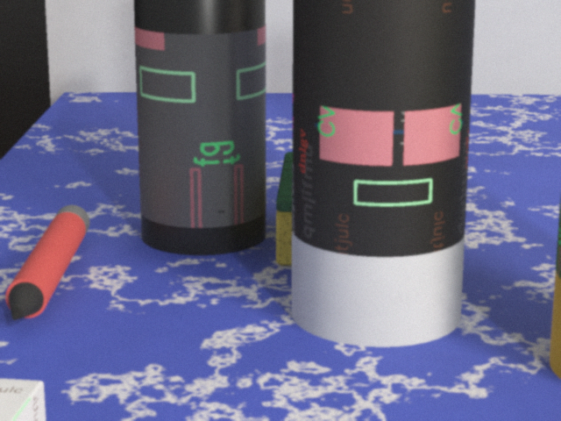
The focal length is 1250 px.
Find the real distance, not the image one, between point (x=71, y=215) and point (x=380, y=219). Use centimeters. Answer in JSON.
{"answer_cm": 20.1}
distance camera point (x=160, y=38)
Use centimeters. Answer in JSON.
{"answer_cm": 61.4}
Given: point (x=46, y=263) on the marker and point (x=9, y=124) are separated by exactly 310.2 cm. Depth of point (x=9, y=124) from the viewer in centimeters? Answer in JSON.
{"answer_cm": 359.4}
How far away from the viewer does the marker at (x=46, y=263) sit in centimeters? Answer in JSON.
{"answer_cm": 57.8}
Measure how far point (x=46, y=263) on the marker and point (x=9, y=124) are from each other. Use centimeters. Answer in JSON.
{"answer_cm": 310.2}
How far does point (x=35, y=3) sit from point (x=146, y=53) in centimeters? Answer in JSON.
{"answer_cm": 300.4}
